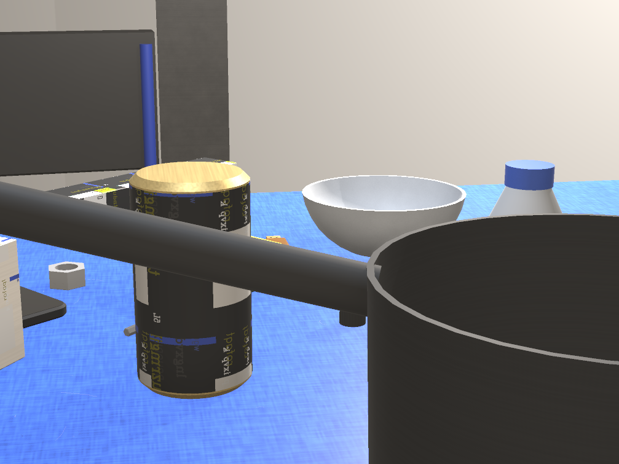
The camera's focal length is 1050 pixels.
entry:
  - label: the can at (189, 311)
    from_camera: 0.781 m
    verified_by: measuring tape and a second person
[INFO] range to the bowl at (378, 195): 1.286 m
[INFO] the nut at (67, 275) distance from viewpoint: 1.058 m
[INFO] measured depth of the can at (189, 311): 0.781 m
